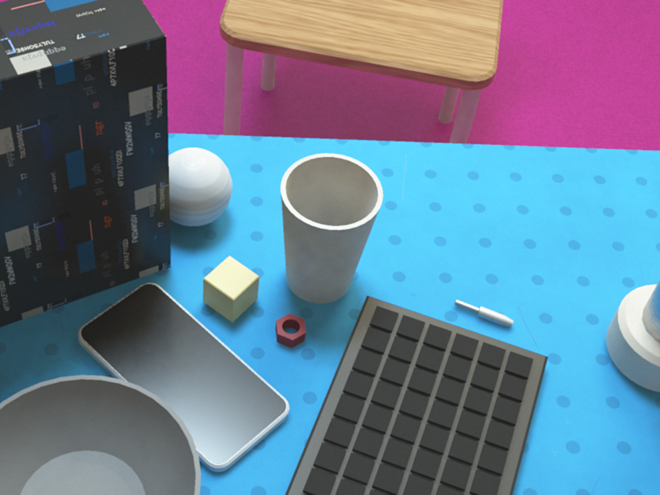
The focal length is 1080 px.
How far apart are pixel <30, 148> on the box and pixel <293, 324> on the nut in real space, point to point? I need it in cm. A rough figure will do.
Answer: The distance is about 22cm.
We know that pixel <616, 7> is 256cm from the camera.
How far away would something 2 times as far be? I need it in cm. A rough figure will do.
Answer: That would be 512cm.
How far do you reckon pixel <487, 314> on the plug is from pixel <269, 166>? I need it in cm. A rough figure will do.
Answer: Straight line: 21cm.
